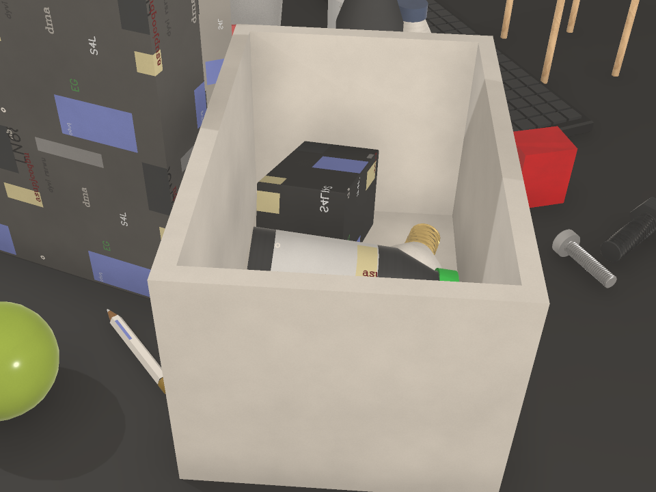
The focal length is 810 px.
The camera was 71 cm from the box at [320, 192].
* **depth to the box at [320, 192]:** 71 cm.
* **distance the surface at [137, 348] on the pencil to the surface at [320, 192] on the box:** 22 cm.
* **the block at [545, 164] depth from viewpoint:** 90 cm.
